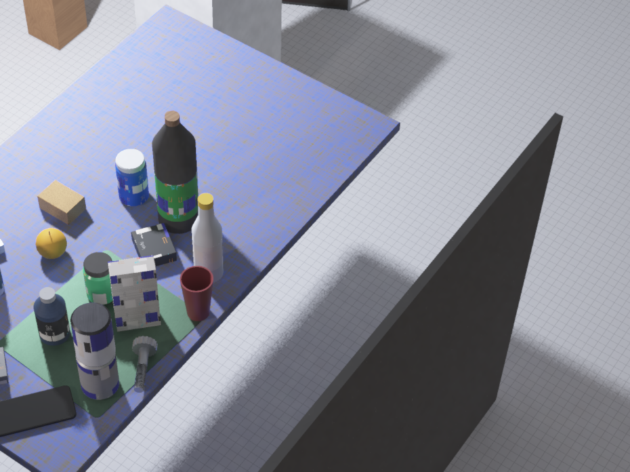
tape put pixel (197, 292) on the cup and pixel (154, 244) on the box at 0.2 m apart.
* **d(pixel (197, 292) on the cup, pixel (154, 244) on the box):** 0.2 m.
